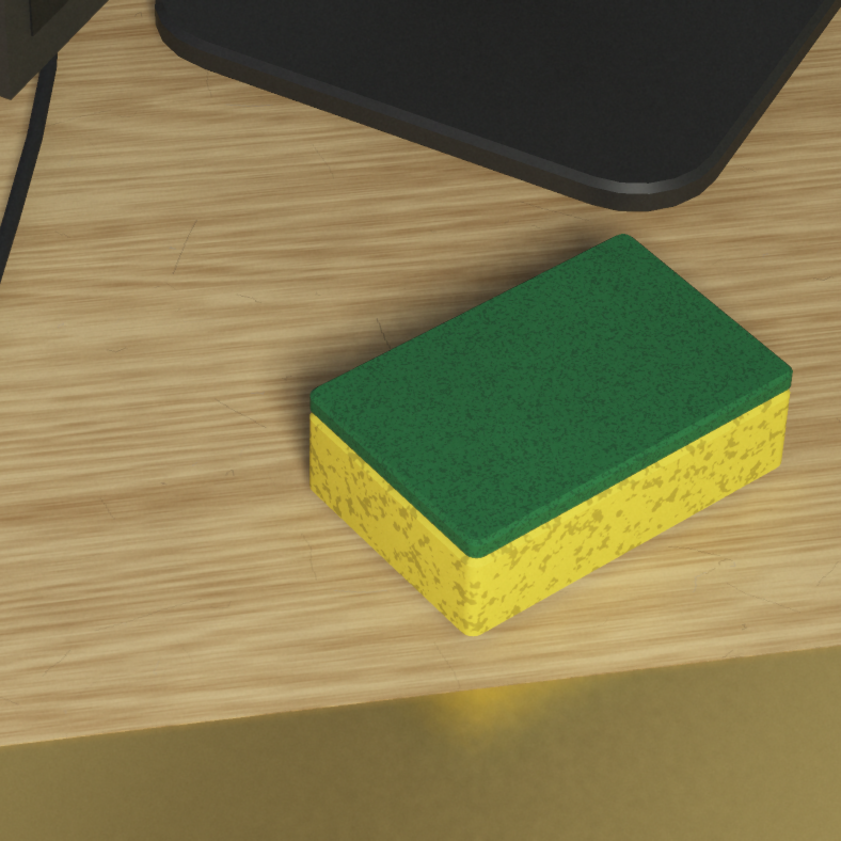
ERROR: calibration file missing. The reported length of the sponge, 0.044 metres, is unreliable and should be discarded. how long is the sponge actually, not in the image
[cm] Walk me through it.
Distance ≈ 88.8 cm
Opposite edges: (358, 533), (735, 321)
Size in the image = √((735 − 358)² + (533 − 321)²) = 433 px
Focal length ≈ 3670 px
Actual size = distance × size in the image ÷ focal length = 88.8 × 433 ÷ 3670 = 10.5 cm
